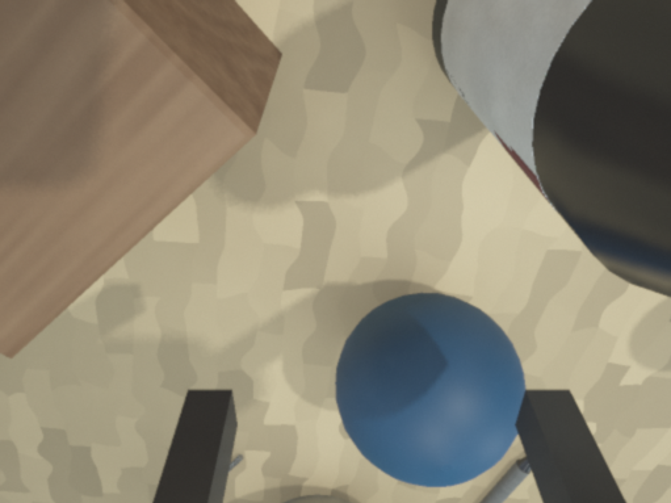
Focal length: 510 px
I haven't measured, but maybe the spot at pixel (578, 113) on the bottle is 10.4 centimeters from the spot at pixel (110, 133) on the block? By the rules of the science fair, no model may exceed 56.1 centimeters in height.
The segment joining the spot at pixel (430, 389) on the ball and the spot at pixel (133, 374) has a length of 13.8 centimeters.
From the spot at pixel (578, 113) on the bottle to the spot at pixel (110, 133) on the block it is 7.6 centimeters.
